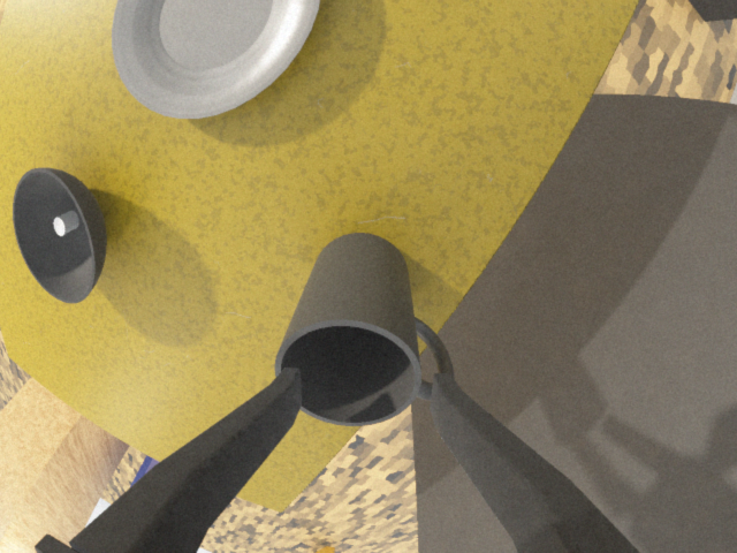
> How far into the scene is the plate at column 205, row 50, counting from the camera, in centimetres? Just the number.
17.1
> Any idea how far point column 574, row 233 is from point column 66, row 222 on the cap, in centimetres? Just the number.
68.9
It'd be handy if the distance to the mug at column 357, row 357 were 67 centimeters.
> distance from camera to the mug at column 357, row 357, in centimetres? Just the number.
21.4
